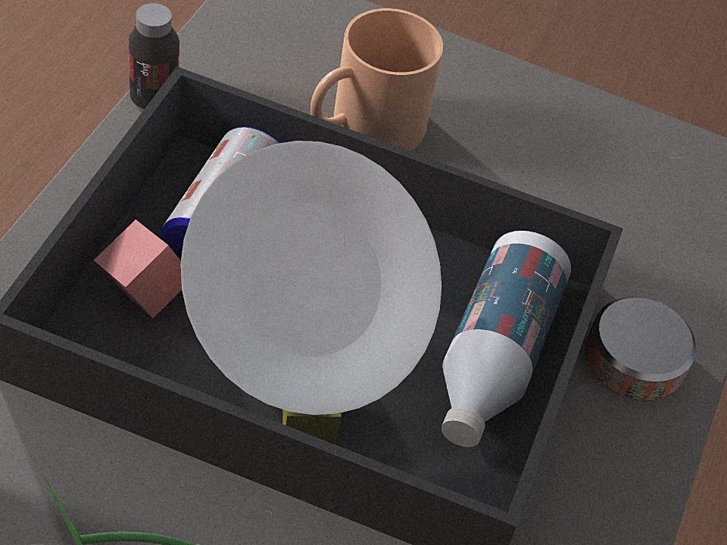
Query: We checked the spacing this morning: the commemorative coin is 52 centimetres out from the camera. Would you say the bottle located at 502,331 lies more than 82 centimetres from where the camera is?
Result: Yep
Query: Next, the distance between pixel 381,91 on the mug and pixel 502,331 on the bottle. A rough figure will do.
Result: Approximately 26 centimetres
